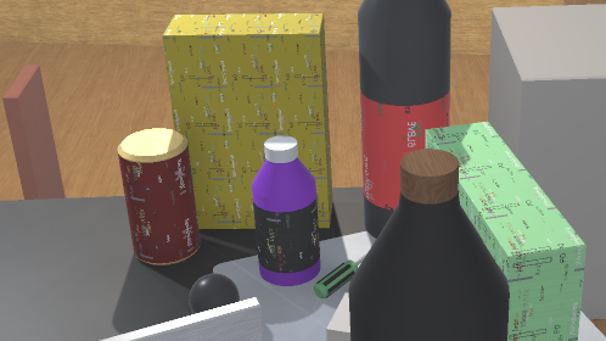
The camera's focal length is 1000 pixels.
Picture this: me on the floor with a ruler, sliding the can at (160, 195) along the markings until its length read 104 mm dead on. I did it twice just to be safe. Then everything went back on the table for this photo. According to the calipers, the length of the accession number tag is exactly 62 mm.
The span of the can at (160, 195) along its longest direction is 104 mm.
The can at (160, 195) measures 50 mm across.
